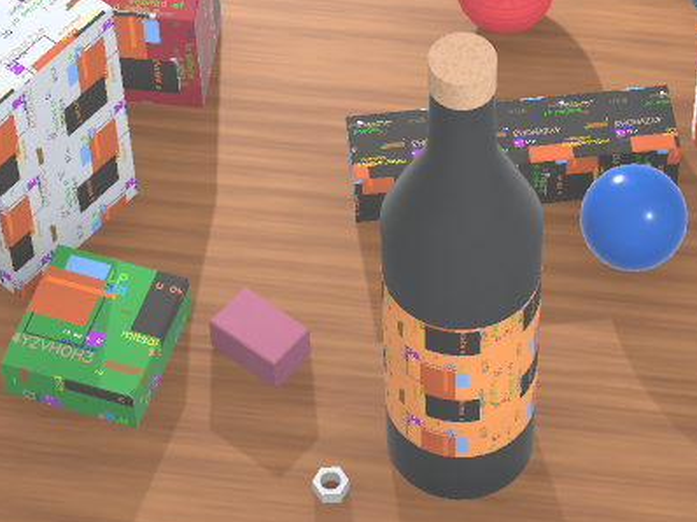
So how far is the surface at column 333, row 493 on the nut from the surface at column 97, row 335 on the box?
0.15 meters.

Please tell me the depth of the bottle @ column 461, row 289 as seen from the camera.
1.38 meters.

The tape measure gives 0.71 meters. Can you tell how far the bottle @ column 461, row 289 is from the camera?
0.71 meters.

